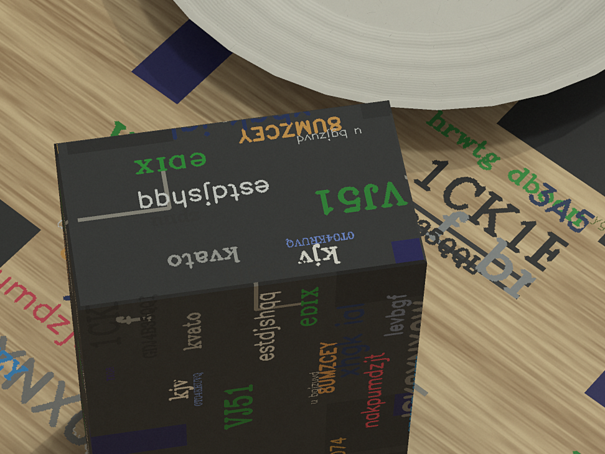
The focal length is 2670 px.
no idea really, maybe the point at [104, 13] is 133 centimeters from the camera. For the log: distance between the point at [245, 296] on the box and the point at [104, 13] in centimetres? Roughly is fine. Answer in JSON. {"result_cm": 28}
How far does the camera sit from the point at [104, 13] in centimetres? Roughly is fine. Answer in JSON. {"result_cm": 101}
